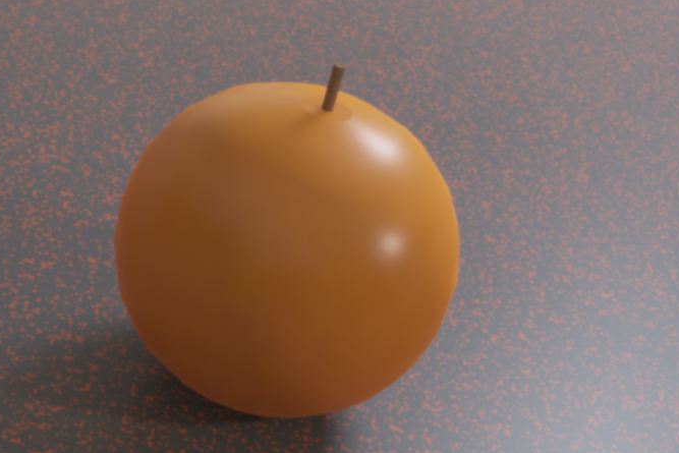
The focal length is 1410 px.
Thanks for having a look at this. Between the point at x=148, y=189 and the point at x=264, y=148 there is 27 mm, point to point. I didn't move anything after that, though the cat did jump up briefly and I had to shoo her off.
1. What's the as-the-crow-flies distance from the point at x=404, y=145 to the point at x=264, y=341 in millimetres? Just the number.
53
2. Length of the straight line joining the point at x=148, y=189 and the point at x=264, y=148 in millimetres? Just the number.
27
